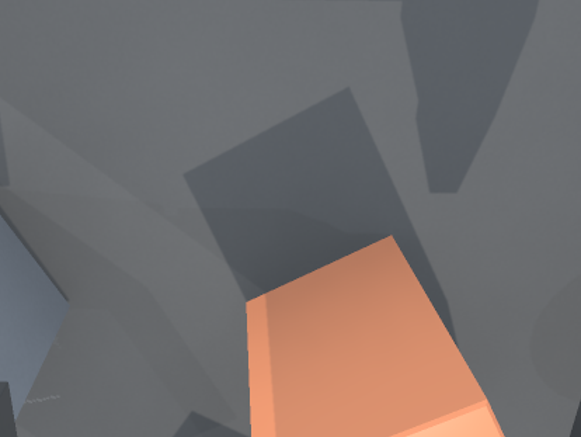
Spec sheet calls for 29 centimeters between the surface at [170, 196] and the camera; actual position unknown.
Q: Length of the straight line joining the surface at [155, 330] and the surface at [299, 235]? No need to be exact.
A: Around 4 centimeters
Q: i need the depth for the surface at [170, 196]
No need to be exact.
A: Around 11 centimeters
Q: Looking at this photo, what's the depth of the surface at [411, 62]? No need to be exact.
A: Around 11 centimeters
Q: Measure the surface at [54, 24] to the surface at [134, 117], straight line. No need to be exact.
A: Around 2 centimeters
